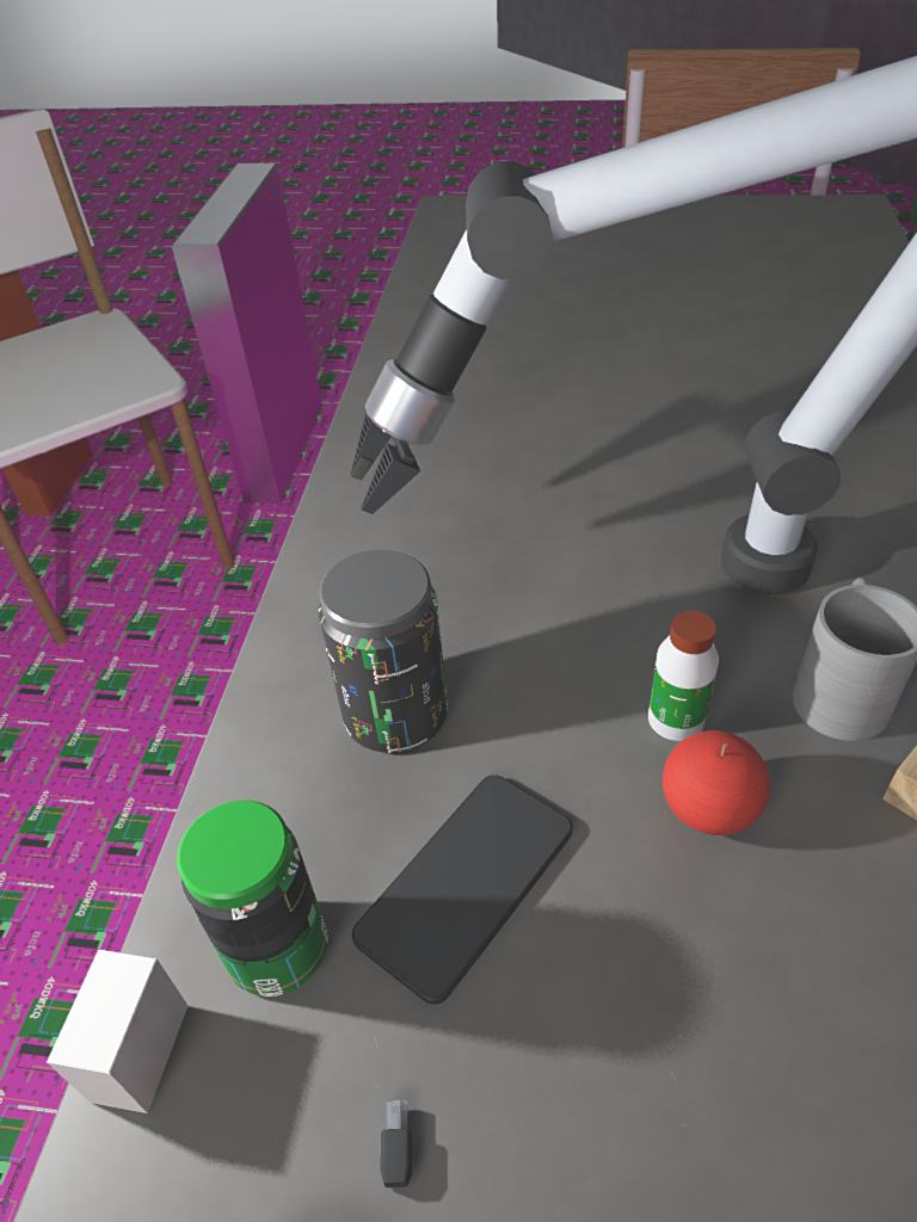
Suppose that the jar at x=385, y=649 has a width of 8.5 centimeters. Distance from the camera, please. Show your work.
Actual span ≈ 8.5 cm (given)
Opposite edges: (329, 656), (440, 645)
Span in the image = sqrt((440 - 329)^2 + (656 - 645)^2) = 112 px
Focal length ≈ 910 px
Distance from the camera = focal length * actual span / span in the image = 910 * 8.5 / 112 = 69.1 cm
